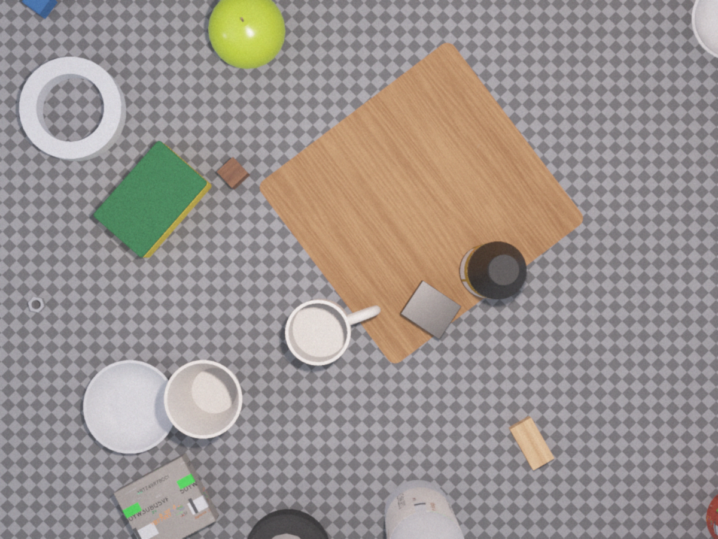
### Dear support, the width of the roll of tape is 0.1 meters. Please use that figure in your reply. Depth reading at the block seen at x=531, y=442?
0.935 meters.

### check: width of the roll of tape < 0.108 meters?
Yes.

